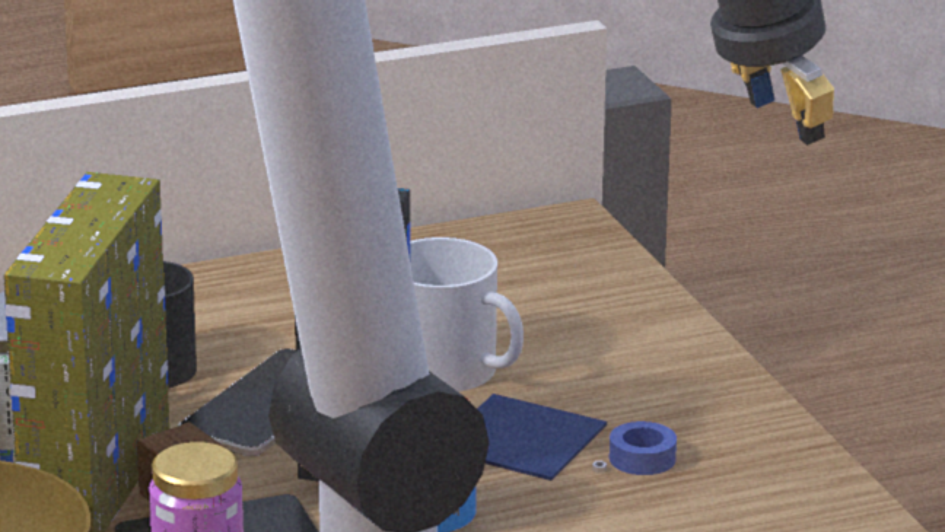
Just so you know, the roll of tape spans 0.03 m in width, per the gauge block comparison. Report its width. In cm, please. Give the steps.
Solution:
Physical size ≈ 3.0 cm (from the question)
So the width is 3.0 cm.
